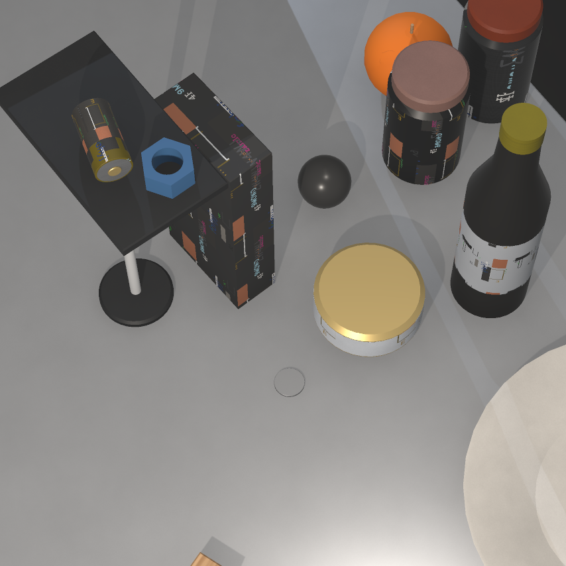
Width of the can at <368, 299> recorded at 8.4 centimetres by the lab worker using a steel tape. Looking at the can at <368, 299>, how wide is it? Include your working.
Physical size: about 8.4 cm, as given
So the width is 8.4 cm.
